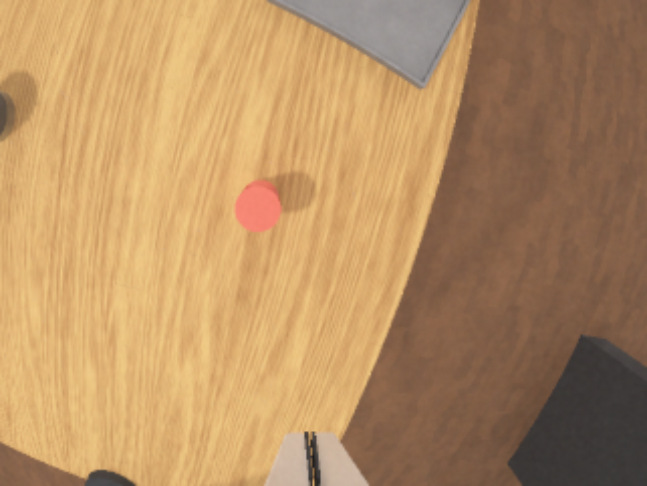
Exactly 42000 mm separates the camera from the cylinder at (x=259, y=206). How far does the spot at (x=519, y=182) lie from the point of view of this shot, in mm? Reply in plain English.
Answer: Roughly 1301 mm.
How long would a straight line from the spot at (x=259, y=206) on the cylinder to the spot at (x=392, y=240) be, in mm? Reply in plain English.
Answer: It comes to 153 mm.
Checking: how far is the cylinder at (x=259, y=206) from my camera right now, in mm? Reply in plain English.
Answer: About 289 mm, going by the photo. Is 42000 mm a typo?
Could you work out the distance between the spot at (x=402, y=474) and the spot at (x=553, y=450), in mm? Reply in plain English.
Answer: I'd say 784 mm.
